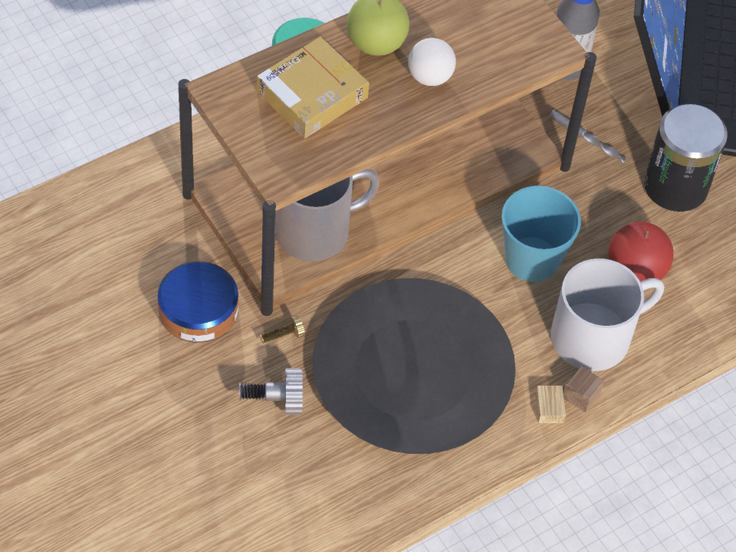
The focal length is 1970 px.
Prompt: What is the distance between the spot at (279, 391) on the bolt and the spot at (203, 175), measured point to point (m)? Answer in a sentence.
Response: In the real scene, the spot at (279, 391) on the bolt and the spot at (203, 175) are separated by 0.31 metres, point to point.

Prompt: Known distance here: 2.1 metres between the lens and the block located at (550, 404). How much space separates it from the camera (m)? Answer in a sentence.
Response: The block located at (550, 404) has a depth from the camera of 2.1 metres.

